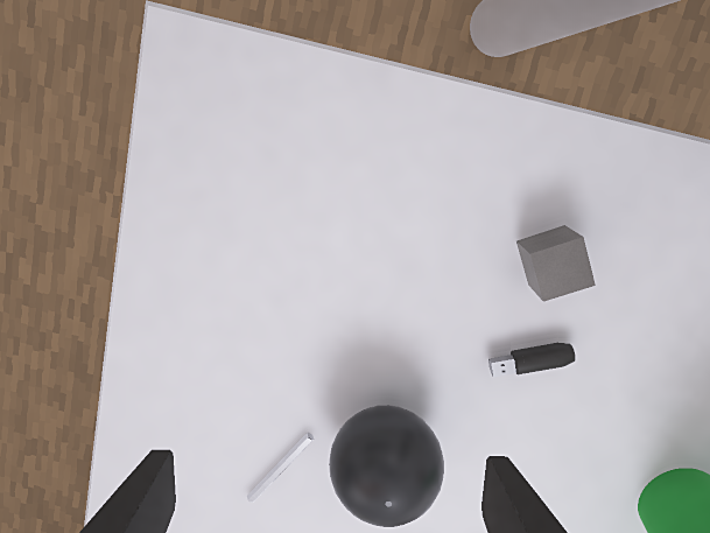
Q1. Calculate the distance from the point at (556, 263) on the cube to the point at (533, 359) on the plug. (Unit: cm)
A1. About 5.5 centimeters.

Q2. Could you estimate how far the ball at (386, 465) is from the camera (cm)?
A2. I'd estimate 24.9 centimeters.

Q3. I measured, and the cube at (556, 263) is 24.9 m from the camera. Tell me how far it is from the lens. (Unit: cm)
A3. It looks closer to 24.9 centimeters, so I'd double-check that 24.9 m.

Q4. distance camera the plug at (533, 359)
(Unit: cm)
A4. Its depth is about 27.6 centimeters.

